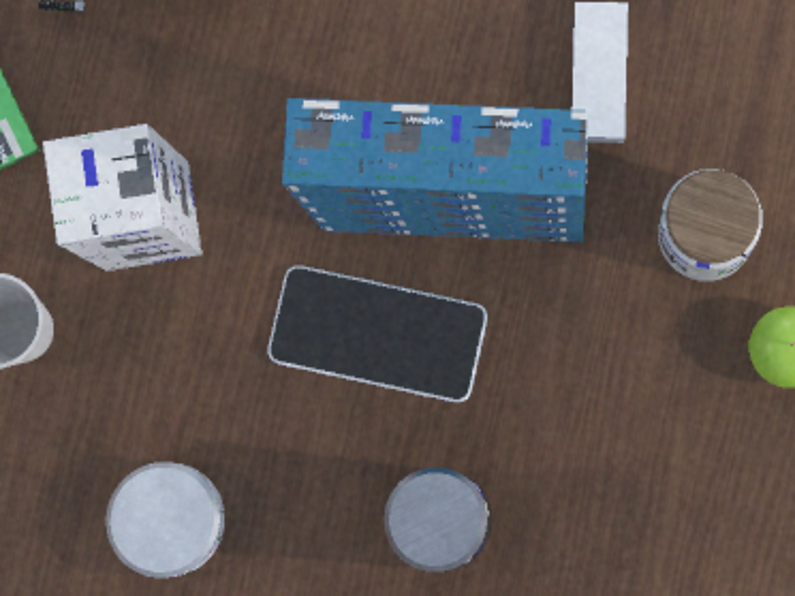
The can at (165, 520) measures 9 cm across.
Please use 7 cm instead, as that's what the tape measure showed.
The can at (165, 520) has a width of 7 cm.
